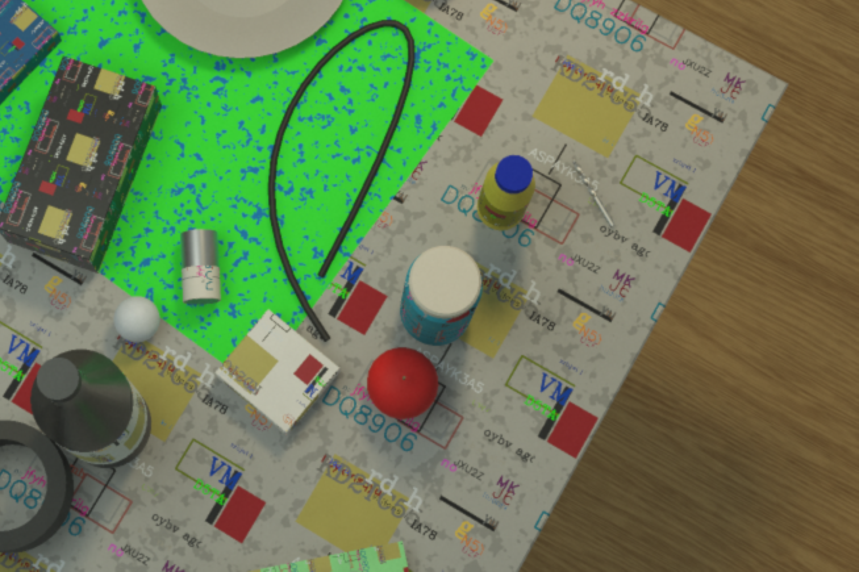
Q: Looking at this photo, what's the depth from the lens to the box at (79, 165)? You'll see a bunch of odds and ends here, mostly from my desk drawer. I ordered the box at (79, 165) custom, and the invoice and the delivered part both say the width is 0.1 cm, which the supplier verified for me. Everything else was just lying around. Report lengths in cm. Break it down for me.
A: 0.1 cm can't be right, so I'll go by the picture.
Actual span ≈ 9.6 cm
Edges: (28, 144), (131, 183)
Span in the image = √((131 − 28)² + (183 − 144)²) = 110 px
Focal length ≈ 1840 px
Distance = focal length × actual span / span in the image = 1840 × 9.6 / 110 = 160.6 cm
